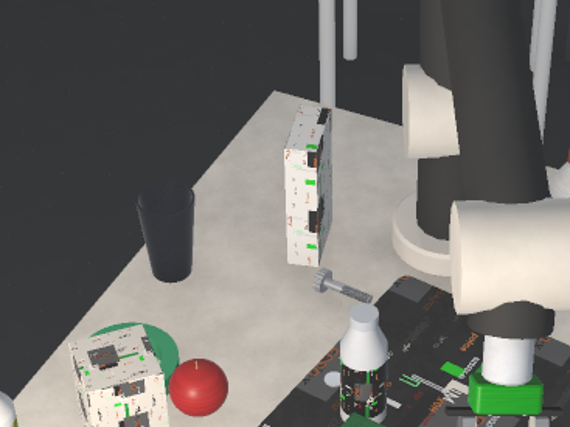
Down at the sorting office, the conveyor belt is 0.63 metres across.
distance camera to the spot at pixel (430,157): 1.87 metres
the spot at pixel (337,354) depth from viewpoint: 1.85 metres
